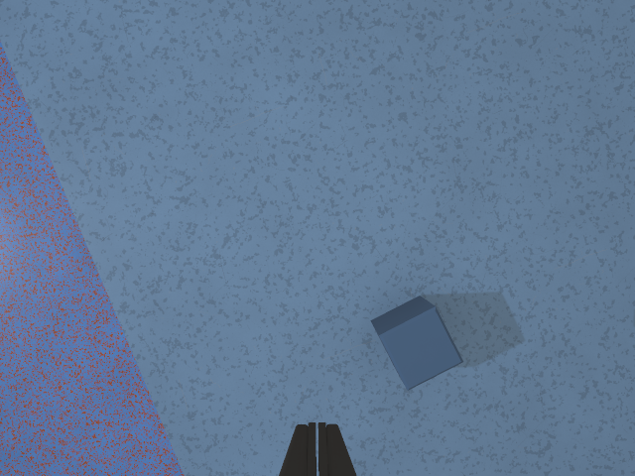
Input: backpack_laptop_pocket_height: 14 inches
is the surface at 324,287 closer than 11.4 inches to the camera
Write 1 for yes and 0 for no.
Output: 1
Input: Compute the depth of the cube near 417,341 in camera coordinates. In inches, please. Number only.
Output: 8.3
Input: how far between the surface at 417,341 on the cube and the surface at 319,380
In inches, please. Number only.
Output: 2.8
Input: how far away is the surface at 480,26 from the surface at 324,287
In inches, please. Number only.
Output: 7.3
